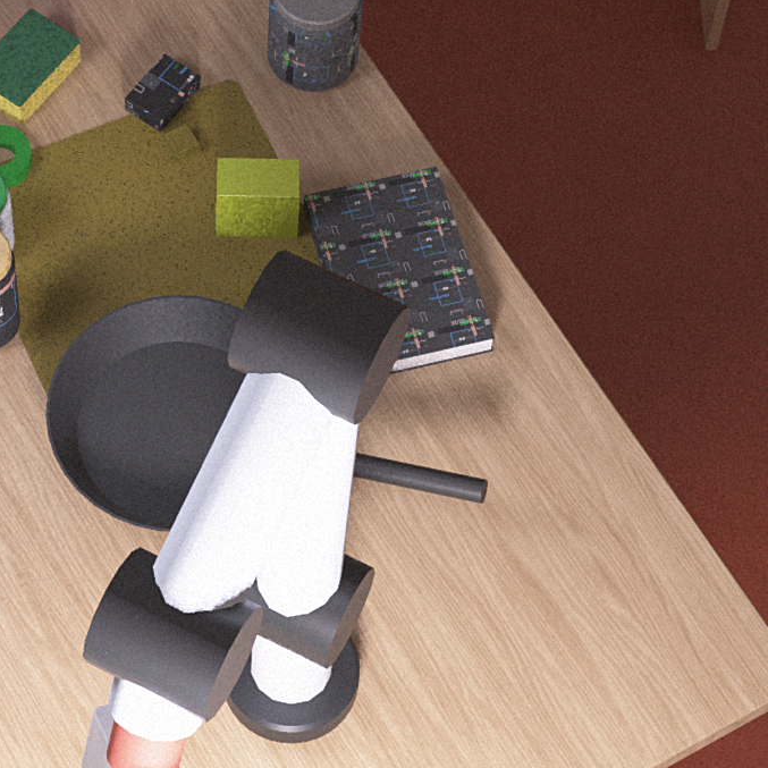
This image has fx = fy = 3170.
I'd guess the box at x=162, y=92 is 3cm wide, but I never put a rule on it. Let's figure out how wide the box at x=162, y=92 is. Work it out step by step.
Distance ≈ 306.3 cm
Edges: (144, 77), (181, 109)
Size in pixels = √((181 - 144)² + (109 - 77)²) = 49 px
Physical size = distance × size in pixels / focal length = 306.3 × 49 / 3170 = 4.7 cm
